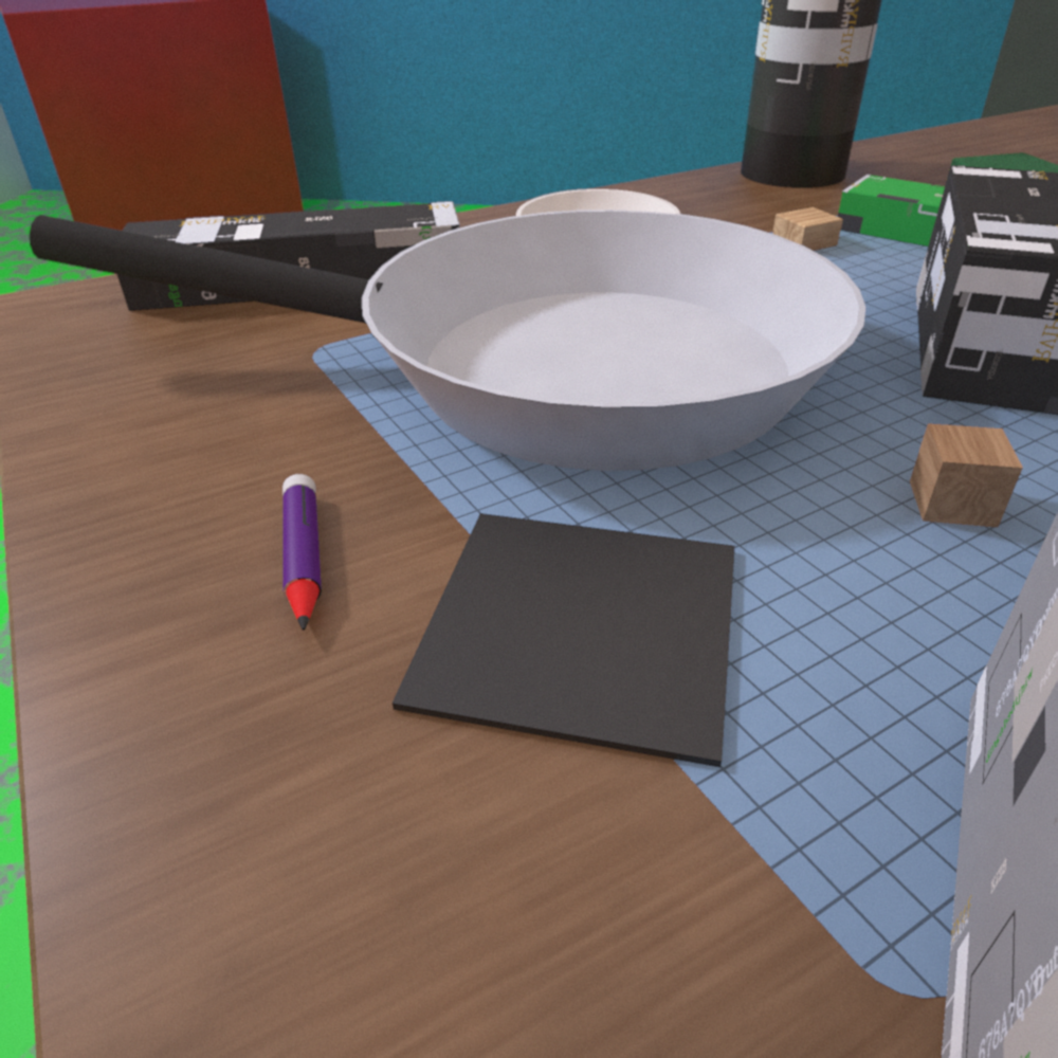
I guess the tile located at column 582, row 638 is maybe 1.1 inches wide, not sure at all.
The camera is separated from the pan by 18.5 inches.
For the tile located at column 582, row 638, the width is 3.9 inches.
